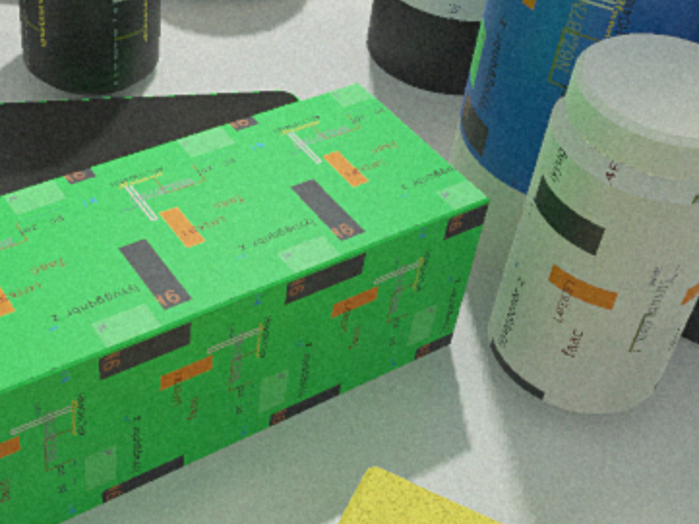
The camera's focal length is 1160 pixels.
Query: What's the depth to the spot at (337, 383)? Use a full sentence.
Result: The spot at (337, 383) has a depth from the camera of 15.5 in.
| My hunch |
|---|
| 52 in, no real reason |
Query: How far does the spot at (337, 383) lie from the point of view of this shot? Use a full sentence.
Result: The depth of the spot at (337, 383) is 15.5 in.
